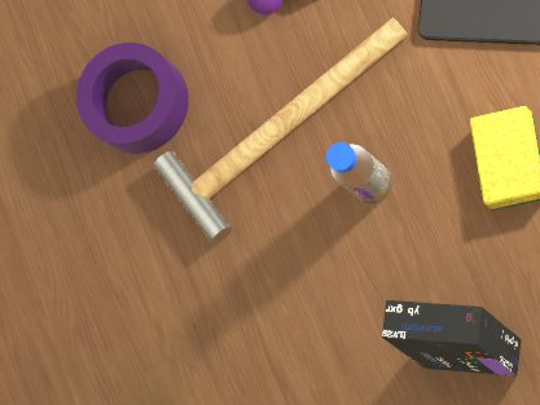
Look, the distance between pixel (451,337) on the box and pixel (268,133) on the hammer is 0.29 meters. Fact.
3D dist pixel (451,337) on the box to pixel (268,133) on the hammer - 0.29 meters
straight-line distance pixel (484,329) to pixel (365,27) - 0.33 meters
